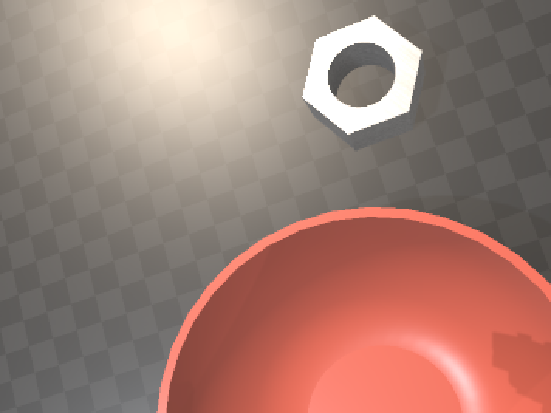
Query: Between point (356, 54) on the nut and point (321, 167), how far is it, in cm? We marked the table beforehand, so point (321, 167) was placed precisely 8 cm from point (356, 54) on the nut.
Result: 8 cm.
